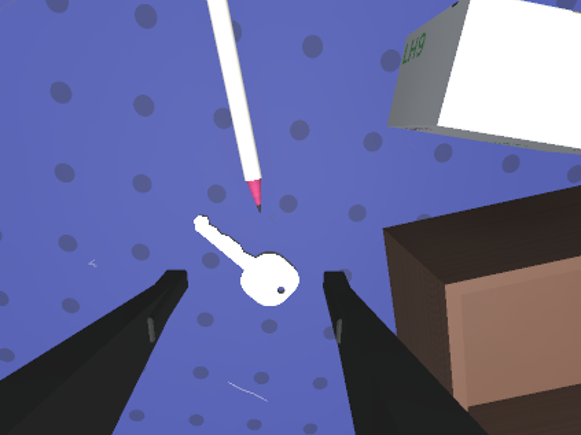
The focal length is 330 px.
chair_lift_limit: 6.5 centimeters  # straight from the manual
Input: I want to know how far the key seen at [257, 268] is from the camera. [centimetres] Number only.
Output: 15.3
